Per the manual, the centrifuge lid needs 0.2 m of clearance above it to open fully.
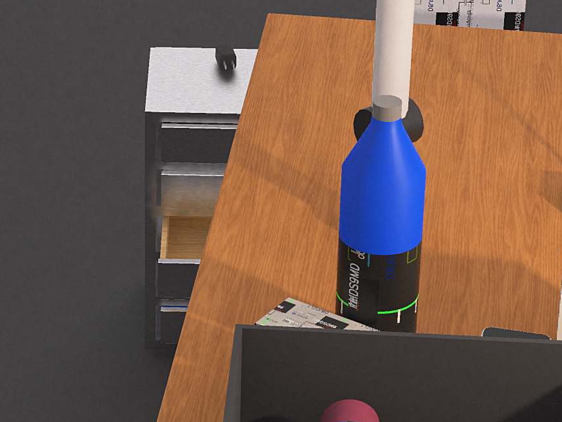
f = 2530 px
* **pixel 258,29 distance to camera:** 5 m.
